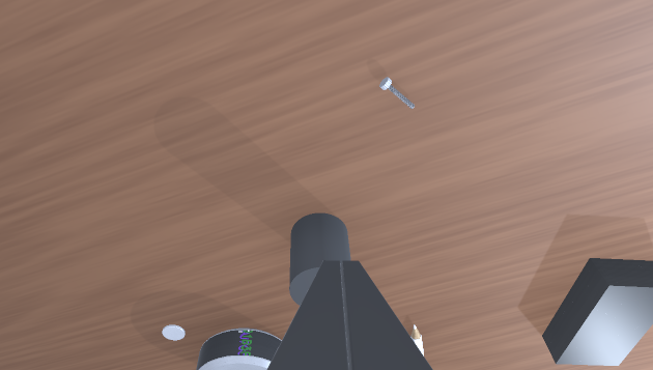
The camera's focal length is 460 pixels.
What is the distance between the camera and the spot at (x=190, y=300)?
14.8 inches
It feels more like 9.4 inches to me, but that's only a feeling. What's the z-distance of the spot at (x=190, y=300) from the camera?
14.8 inches
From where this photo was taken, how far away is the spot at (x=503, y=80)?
10.9 inches
